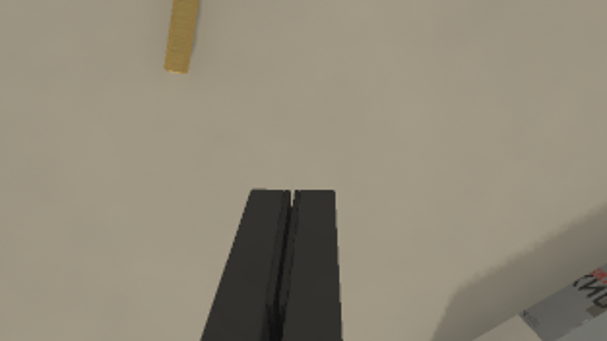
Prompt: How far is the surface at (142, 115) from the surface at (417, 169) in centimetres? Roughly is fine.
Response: Approximately 11 cm.

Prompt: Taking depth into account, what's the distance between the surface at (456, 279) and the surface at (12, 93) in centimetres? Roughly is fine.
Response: Approximately 19 cm.

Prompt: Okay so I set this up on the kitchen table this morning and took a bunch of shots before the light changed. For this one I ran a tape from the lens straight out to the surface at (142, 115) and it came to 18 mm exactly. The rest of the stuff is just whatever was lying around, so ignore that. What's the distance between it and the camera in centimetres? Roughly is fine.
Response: That 18 mm doesn't fit this picture. I'd estimate 18 cm.

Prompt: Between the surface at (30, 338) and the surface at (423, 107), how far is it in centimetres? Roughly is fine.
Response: Approximately 17 cm.

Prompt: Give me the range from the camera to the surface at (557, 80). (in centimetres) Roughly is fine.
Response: Approximately 20 cm.

